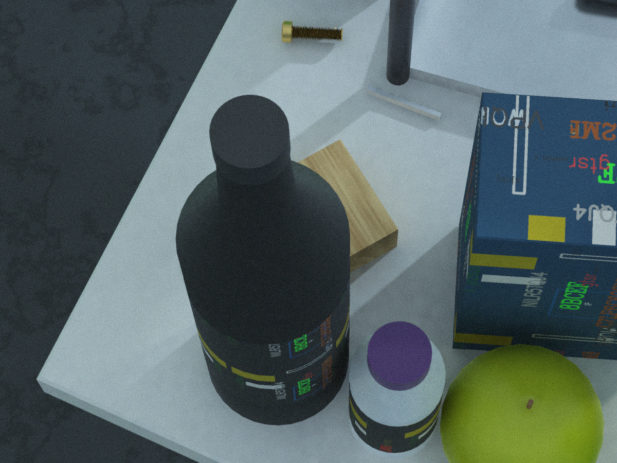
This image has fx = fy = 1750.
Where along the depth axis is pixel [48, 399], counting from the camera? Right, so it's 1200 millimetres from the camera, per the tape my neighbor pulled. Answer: 1200 millimetres, going by the figure you gave.
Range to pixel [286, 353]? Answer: The depth is 592 millimetres.
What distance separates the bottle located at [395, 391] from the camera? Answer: The camera is 608 millimetres from the bottle located at [395, 391].
